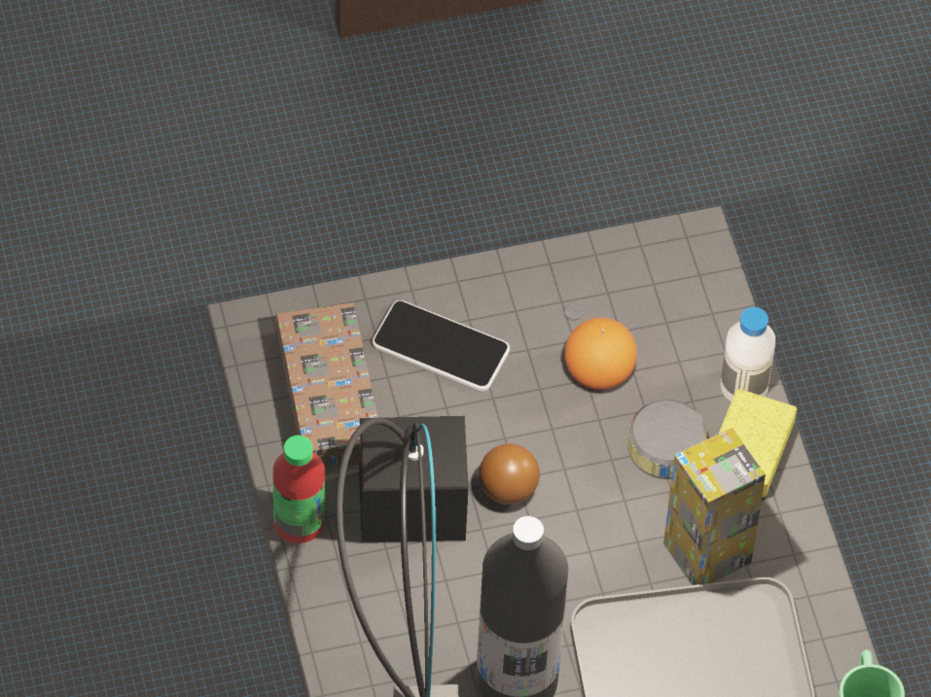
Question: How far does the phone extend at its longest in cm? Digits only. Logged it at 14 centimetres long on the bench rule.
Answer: 14

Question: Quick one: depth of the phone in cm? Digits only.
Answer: 469

